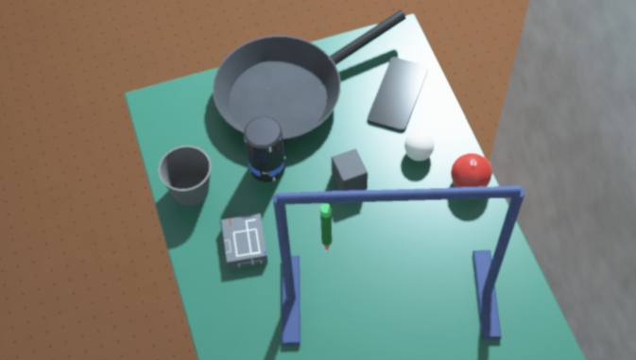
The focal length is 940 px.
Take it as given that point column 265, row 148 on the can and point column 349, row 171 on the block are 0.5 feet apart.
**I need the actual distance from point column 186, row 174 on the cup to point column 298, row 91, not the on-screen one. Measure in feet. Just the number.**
0.9

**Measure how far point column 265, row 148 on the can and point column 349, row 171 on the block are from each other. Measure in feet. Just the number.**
0.5

